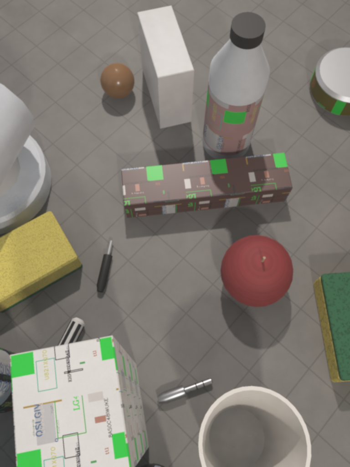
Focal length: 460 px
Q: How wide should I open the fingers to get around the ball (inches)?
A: 1.6
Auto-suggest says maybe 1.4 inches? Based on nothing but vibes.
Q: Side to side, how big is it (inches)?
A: 1.6
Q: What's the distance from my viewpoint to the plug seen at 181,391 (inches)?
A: 17.9
